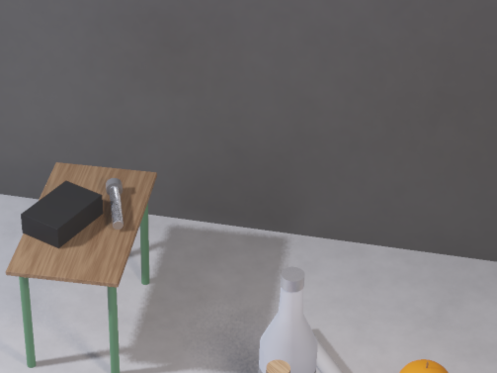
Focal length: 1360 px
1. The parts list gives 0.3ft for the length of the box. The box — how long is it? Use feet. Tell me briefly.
The longest visible dimension of the box is 0.3ft.
